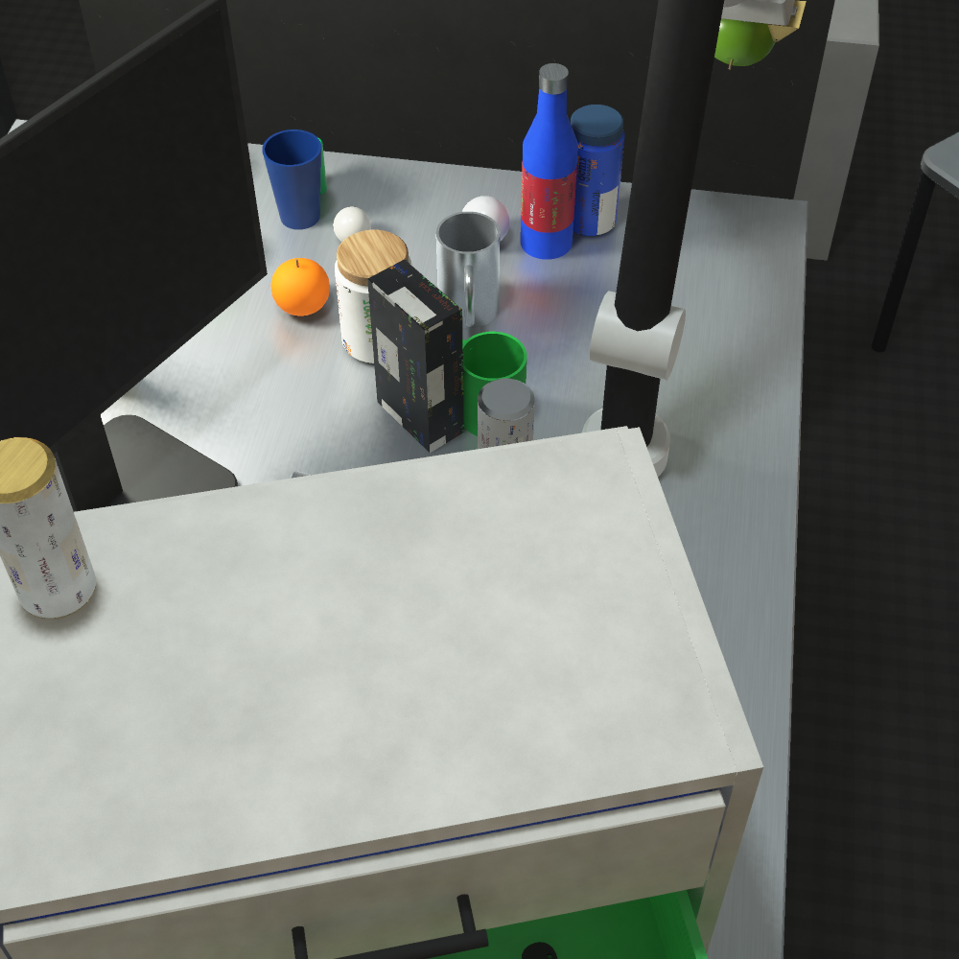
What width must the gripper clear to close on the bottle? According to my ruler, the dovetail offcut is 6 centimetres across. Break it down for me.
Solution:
Depth ≈ 158.5 cm
Endpoints: (523, 160), (577, 162)
Apparent span = √((577 − 523)² + (162 − 160)²) = 54 px
Focal length ≈ 1470 px
Physical span = depth × apparent span / focal length = 158.5 × 54 / 1470 = 5.8 cm
